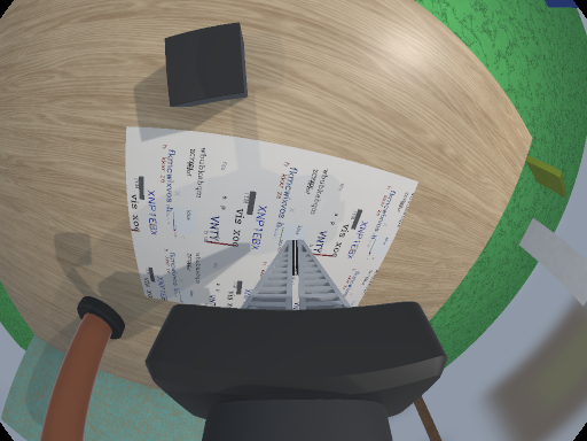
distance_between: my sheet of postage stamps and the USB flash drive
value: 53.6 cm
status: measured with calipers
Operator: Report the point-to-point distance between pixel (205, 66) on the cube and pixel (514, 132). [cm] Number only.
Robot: 40.9
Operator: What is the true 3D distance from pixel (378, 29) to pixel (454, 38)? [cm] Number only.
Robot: 10.5
